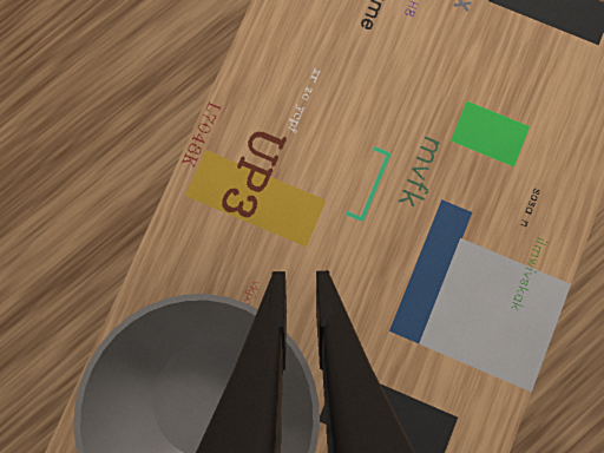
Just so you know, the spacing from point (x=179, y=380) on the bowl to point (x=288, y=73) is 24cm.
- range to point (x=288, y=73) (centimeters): 34.8
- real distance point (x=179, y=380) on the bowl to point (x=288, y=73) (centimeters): 24
